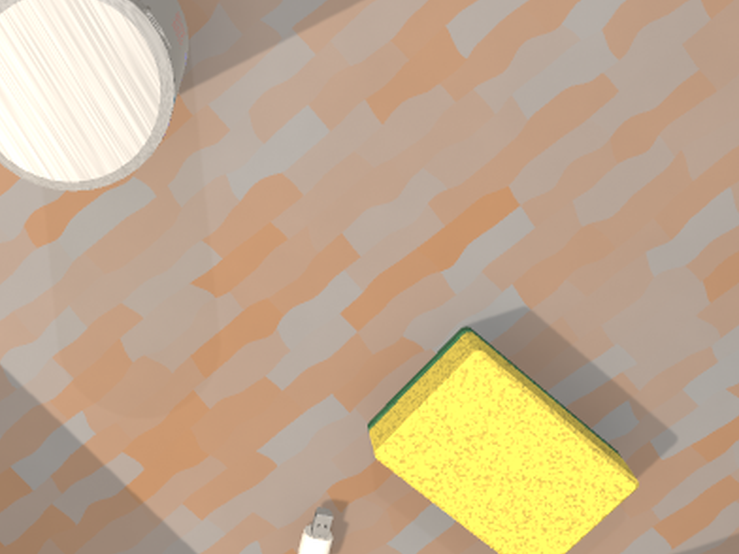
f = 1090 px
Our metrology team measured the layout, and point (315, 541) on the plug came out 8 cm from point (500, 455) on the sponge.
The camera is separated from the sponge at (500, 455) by 39.7 cm.
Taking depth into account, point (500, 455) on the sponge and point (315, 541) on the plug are 8 cm apart.
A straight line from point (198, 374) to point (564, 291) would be 13.7 cm long.
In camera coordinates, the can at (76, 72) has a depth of 26.4 cm.
